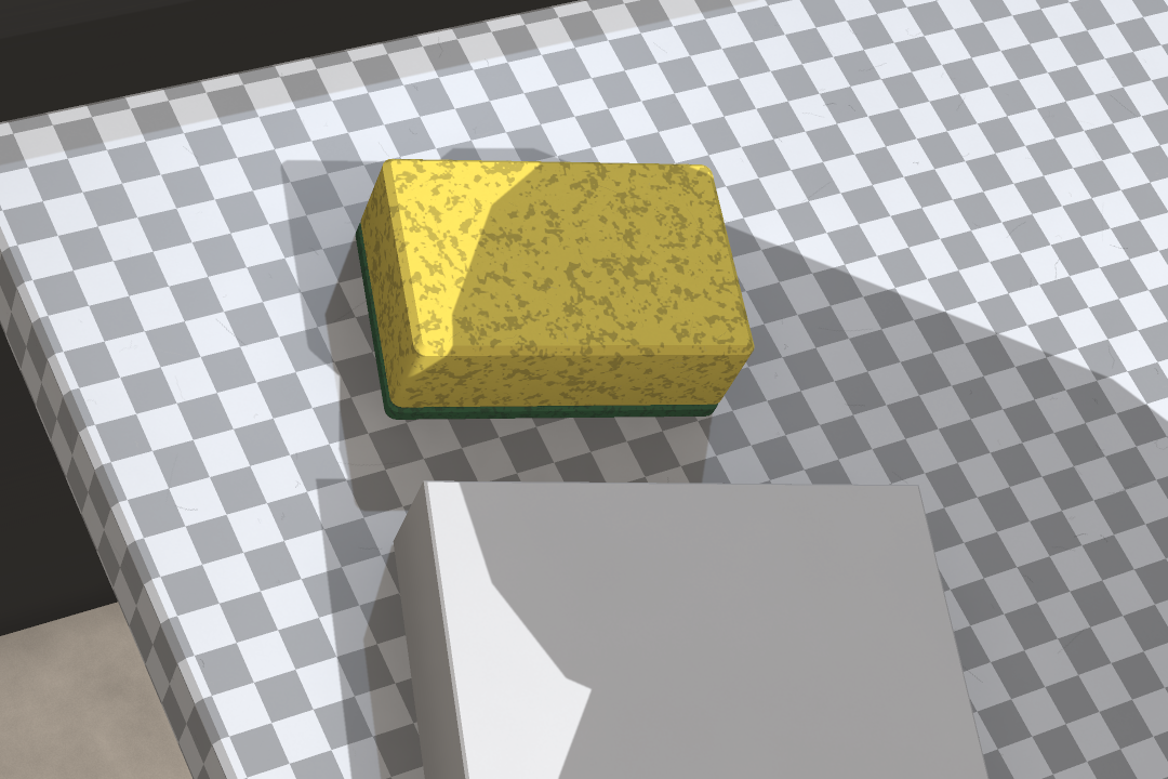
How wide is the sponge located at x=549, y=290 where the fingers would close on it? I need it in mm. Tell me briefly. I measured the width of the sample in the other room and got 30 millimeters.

The width of the sponge located at x=549, y=290 is 73 millimeters.

